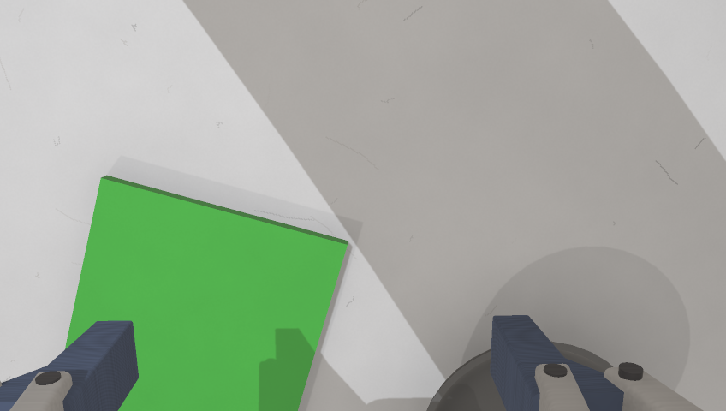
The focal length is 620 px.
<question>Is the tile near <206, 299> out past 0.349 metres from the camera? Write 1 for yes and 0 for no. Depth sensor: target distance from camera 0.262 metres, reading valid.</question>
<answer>0</answer>
